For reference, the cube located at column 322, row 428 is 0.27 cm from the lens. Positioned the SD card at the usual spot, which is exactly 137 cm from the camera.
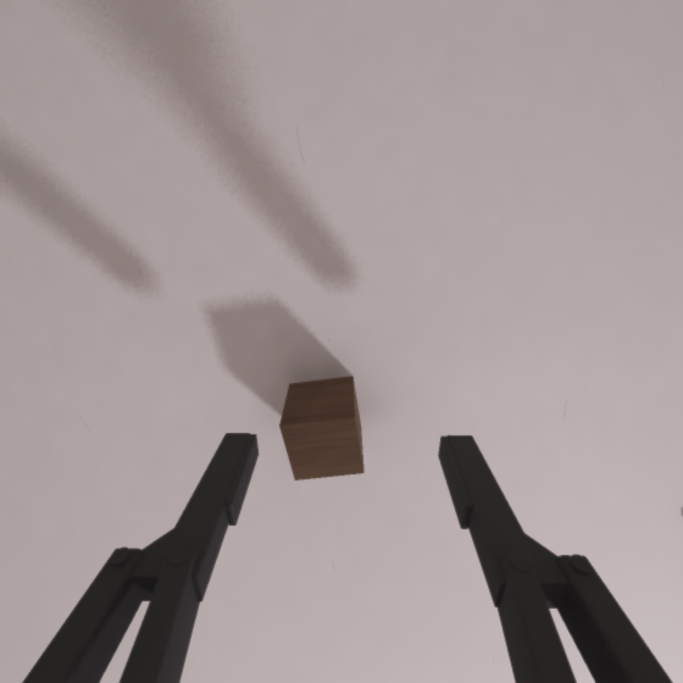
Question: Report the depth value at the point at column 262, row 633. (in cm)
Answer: 28.4 cm

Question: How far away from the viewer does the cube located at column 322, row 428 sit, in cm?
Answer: About 15.3 cm, going by the photo. Is 0.27 cm a typo?

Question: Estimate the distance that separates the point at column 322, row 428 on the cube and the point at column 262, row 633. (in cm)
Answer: 23.7 cm

